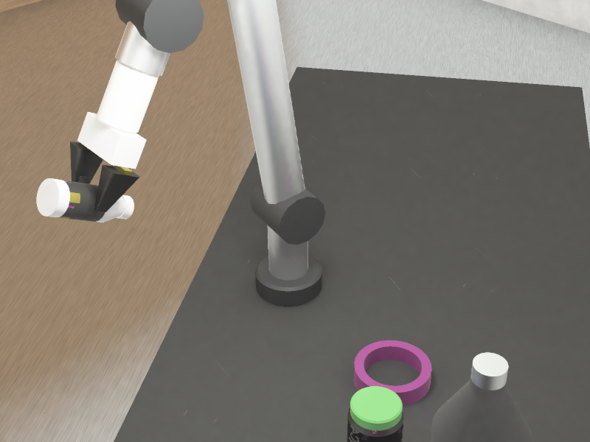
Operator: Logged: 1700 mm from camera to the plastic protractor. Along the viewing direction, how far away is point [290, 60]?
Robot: About 3670 mm.
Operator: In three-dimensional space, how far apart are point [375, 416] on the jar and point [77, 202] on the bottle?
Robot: I'd say 426 mm.
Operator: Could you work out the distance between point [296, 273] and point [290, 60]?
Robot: The distance is about 2436 mm.
